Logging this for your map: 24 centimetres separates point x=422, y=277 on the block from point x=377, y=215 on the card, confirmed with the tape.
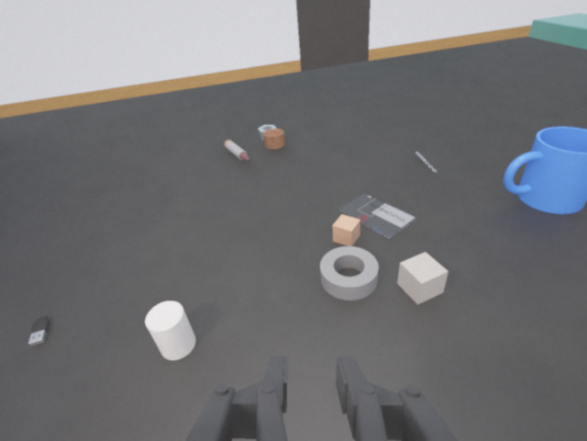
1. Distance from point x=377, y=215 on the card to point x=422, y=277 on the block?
24 centimetres
